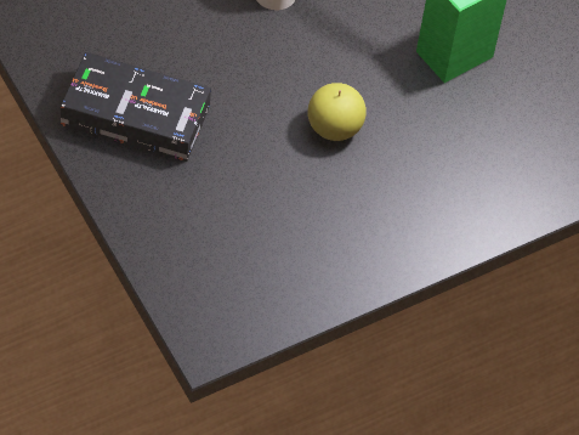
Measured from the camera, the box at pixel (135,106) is 2.63 metres away.
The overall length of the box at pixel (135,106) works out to 0.17 metres.
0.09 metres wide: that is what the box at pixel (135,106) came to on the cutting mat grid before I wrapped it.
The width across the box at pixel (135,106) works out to 0.09 metres.
